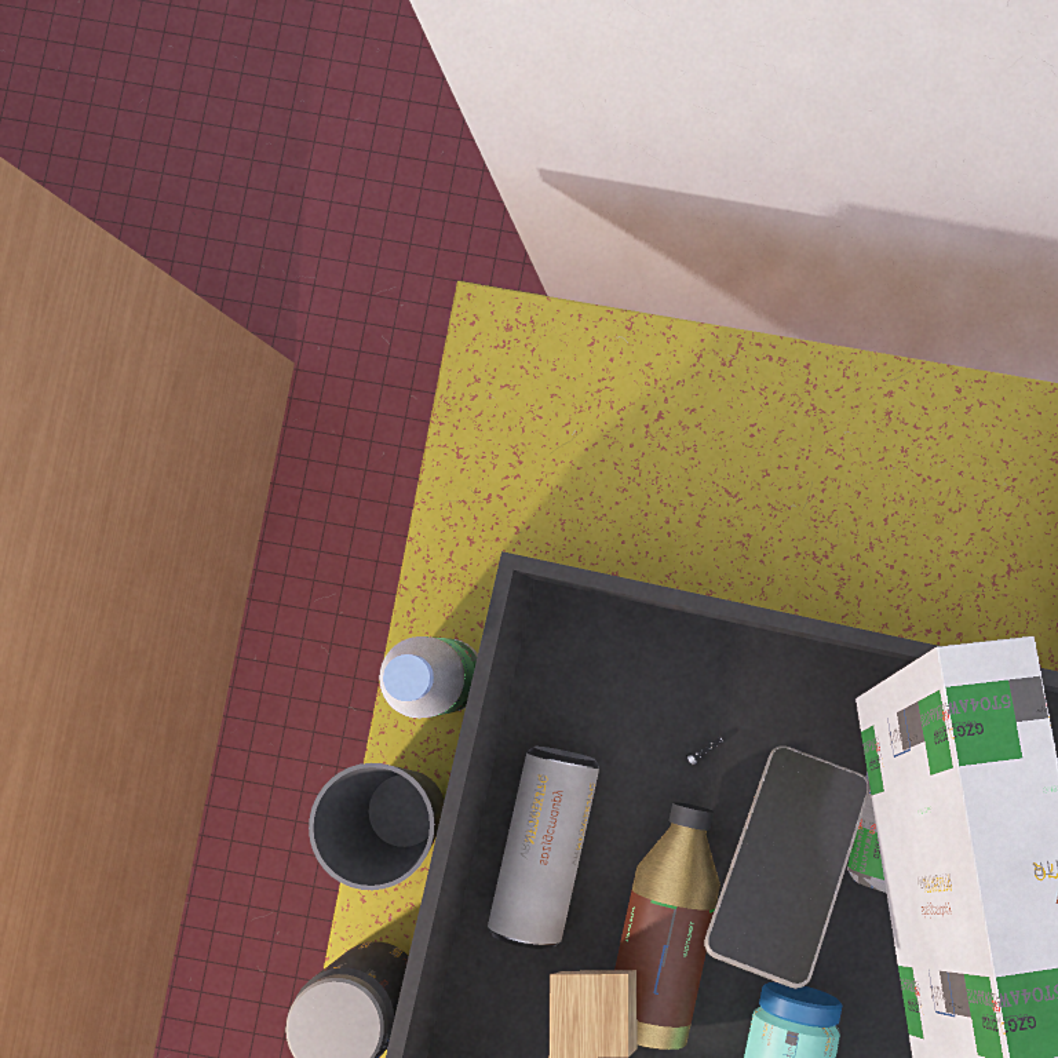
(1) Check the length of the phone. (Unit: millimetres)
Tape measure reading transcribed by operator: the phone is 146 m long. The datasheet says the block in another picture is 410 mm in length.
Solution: That 146 m doesn't fit this picture. I'd estimate 146 mm.
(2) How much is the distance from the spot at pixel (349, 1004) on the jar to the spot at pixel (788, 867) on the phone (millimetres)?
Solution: It's about 298 mm.
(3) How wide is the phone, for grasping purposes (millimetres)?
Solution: Probably around 71 mm.
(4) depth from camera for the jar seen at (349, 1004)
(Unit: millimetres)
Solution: The jar seen at (349, 1004) sits about 934 mm away.
